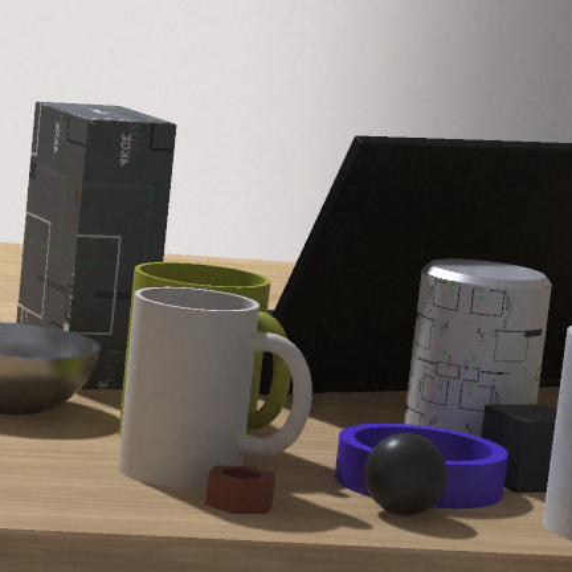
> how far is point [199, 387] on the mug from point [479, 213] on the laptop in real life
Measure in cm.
Approximately 31 centimetres.
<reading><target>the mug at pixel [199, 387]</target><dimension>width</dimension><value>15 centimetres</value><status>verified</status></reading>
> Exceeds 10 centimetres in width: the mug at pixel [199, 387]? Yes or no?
yes
